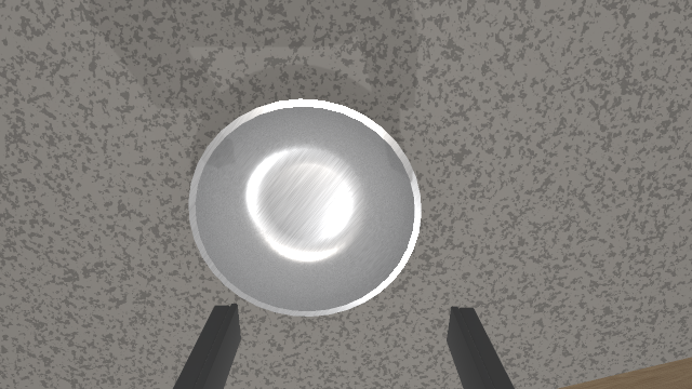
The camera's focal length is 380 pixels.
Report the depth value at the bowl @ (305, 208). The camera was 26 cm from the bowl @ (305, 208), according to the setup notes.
26 cm
